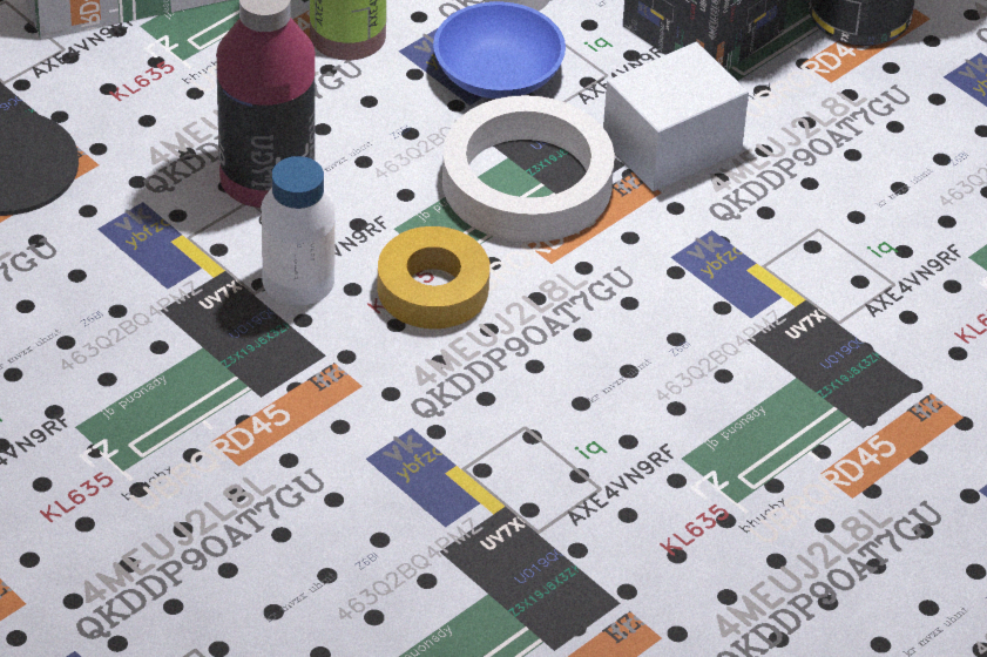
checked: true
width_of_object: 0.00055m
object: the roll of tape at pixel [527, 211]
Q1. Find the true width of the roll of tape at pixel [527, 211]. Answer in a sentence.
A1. I think there's been a mix-up: it looks like 0.1m, not 0.00055m.

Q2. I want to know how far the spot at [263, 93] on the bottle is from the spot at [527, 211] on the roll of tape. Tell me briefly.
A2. Looks like 0.17m.

